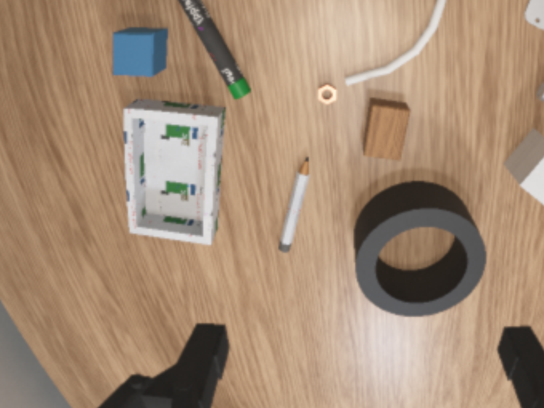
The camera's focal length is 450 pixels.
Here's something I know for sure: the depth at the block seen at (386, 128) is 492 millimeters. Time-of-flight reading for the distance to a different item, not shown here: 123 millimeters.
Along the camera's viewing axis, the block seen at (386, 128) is 492 millimeters out.
